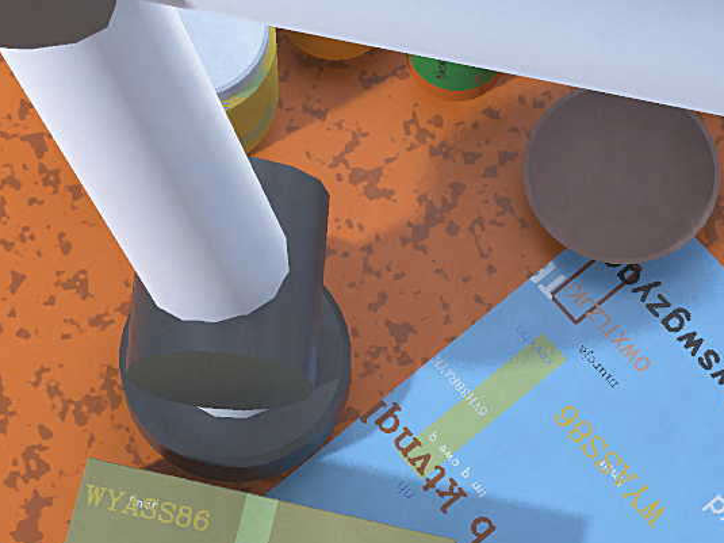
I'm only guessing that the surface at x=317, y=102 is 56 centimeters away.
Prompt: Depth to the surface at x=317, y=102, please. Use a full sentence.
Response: The distance between the lens and the surface at x=317, y=102 is 177 centimeters.

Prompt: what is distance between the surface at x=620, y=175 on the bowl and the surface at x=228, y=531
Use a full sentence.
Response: The direct distance between the surface at x=620, y=175 on the bowl and the surface at x=228, y=531 works out to 30 centimeters.

